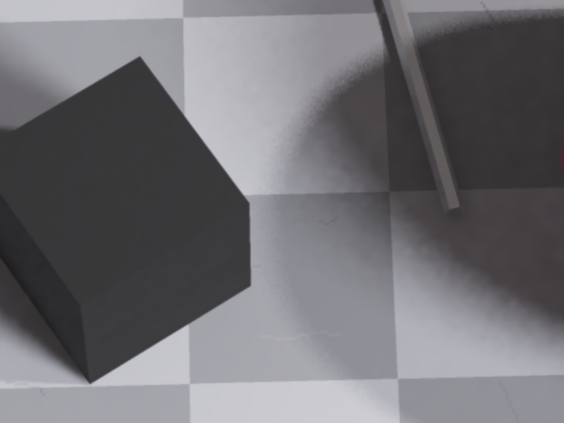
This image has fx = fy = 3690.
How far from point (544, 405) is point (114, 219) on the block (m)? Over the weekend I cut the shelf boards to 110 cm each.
0.073 m
